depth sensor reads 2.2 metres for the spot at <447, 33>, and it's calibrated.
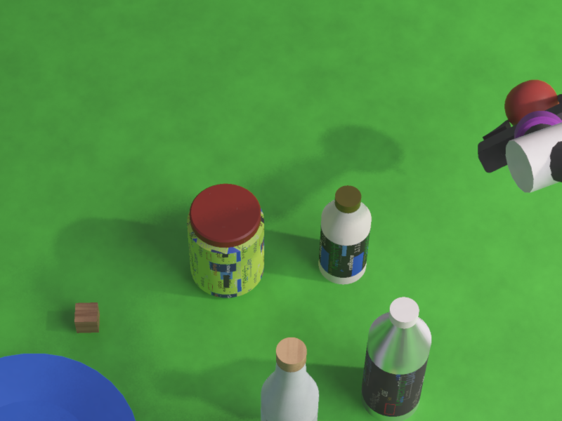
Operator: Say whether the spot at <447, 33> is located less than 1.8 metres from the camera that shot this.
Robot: no
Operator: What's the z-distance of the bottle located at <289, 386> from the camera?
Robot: about 1.6 metres
